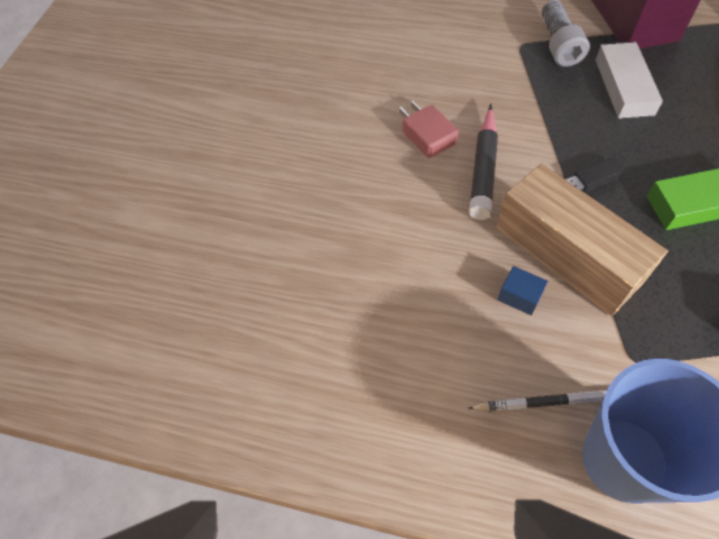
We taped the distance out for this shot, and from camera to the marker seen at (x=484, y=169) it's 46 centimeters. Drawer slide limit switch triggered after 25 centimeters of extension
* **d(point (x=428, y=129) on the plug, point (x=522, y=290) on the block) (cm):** 16
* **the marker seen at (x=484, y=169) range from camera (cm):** 46
